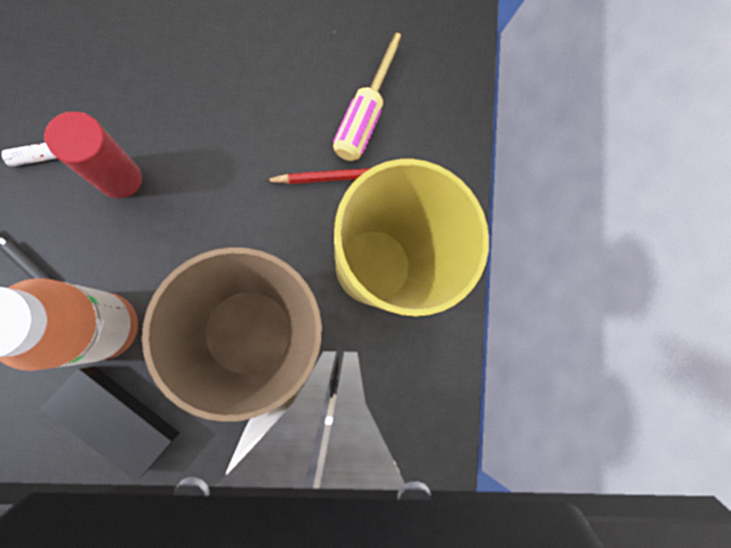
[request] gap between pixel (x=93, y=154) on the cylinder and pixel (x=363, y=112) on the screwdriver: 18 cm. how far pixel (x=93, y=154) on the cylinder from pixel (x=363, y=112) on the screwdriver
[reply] 18 cm
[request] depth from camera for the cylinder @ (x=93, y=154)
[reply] 23.9 cm
